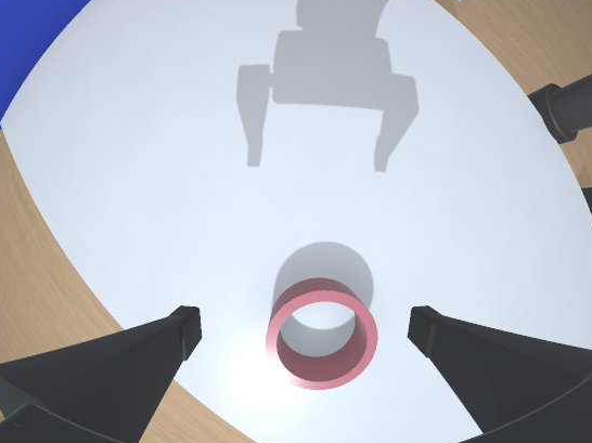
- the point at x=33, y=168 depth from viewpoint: 25.1 cm.
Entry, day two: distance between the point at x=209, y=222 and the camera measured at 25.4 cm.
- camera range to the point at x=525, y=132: 25.8 cm.
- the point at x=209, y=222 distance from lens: 25.4 cm.
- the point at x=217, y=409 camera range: 25.5 cm.
